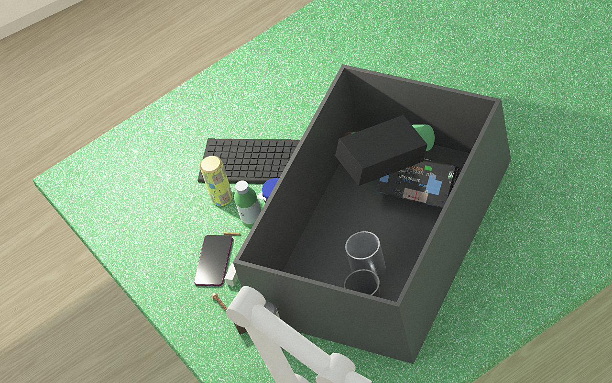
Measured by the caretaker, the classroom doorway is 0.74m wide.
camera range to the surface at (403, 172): 4.79m
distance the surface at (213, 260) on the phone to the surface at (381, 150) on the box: 0.5m
